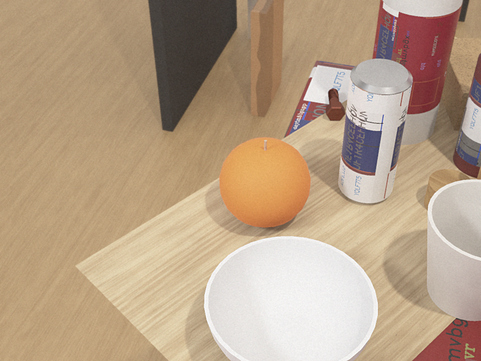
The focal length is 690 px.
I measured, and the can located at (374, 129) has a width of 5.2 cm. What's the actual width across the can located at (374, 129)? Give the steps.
True span: about 5.2 cm (your figure)
No estimate is needed, so the answer is 5.2 cm.
